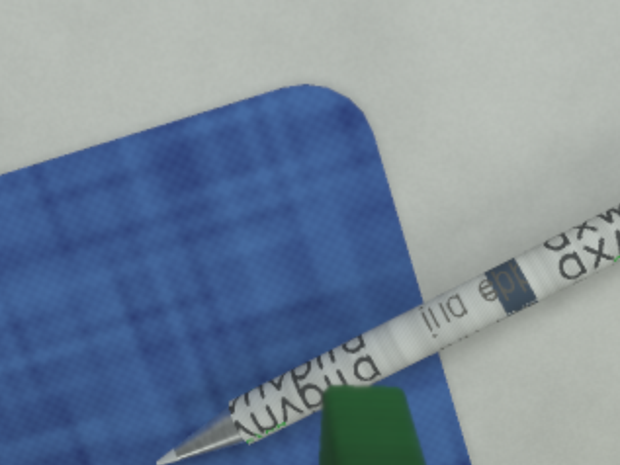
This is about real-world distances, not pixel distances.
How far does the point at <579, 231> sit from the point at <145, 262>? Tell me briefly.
Roughly 2.9 inches.
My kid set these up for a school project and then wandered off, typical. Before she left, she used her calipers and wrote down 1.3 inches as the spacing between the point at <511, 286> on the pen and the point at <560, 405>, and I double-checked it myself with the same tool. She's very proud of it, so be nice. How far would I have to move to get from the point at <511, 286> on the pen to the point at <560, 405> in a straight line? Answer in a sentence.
No need to estimate: it's 1.3 inches.
